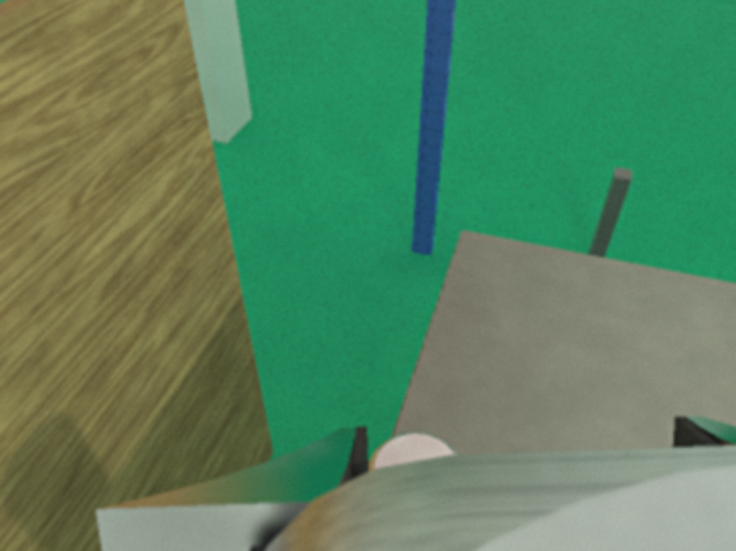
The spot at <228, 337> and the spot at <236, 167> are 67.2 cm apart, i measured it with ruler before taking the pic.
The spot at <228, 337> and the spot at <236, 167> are 67.2 cm apart.
